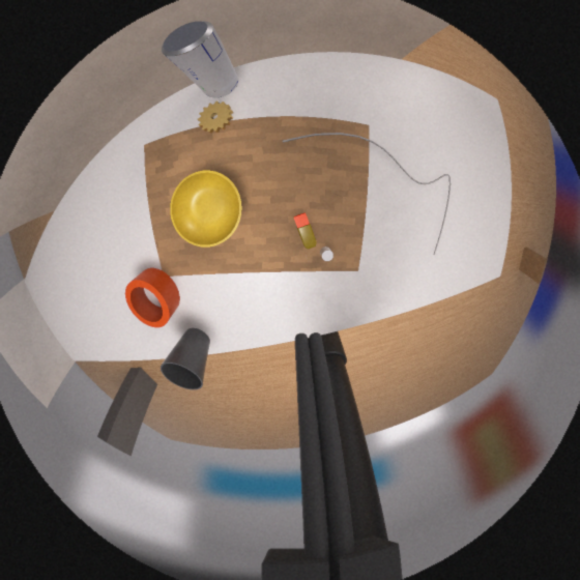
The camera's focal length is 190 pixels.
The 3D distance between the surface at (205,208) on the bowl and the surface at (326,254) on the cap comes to 19.2 cm.
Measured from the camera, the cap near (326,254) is 27.7 cm away.
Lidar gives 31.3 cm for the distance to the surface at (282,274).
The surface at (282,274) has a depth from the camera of 31.3 cm.
